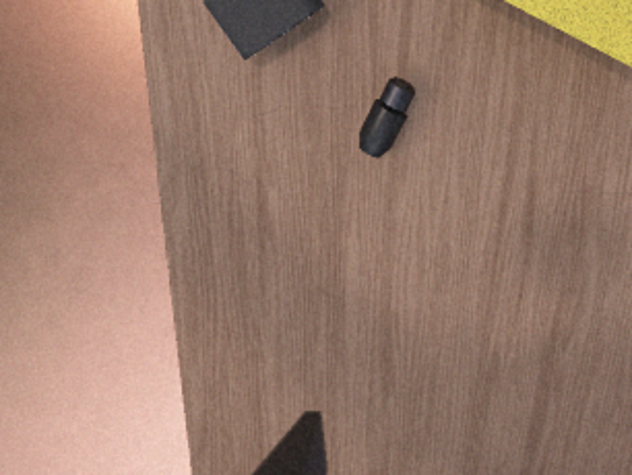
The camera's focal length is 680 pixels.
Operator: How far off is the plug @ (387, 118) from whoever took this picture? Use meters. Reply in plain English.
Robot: That's 0.329 m.
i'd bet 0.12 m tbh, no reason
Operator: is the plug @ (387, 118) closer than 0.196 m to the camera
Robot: nope
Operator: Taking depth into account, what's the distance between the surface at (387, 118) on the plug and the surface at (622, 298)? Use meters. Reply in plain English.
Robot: I get 0.169 m.
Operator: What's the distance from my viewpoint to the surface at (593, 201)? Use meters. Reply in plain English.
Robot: Approximately 0.343 m.
